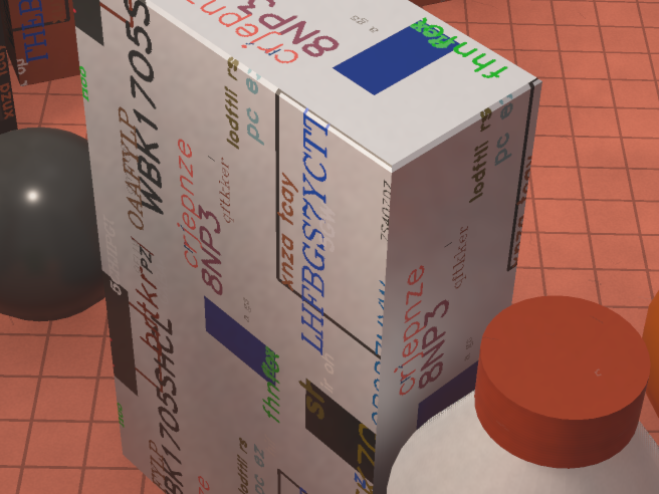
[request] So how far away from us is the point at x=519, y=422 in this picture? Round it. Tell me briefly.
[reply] Estimated at 27 cm.
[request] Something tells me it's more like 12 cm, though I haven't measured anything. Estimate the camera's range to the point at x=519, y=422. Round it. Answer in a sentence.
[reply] It's 27 cm away.
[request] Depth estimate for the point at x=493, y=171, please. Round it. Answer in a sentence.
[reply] I'd estimate 30 cm.
